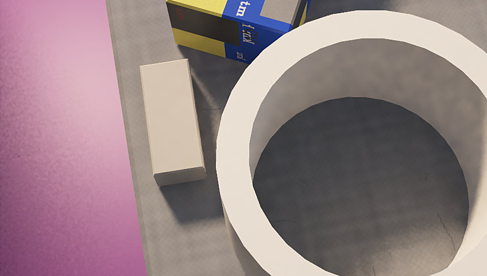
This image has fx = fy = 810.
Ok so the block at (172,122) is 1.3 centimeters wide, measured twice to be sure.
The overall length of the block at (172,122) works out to 3.2 centimeters.
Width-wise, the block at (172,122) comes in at 1.3 centimeters.
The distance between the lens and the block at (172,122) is 20.7 centimeters.
